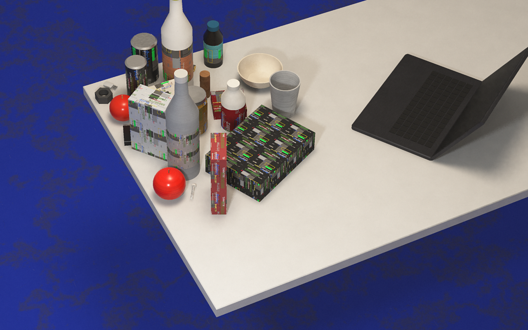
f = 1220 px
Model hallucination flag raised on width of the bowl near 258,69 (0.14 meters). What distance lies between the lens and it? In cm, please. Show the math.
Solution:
Actual size ≈ 8.2 cm
Edges: (244, 57), (269, 77)
Size in the image = √((269 − 244)² + (77 − 57)²) = 32 px
Distance from the camera = focal length × actual size / size in the image = 1220 × 8.2 / 32 = 312.6 cm
